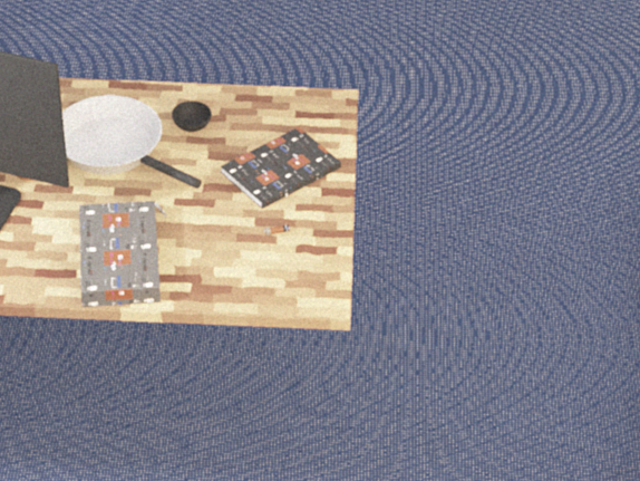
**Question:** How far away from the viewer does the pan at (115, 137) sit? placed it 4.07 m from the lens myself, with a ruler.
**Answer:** 4.07 m

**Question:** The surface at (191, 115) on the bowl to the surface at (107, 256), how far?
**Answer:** 0.52 m

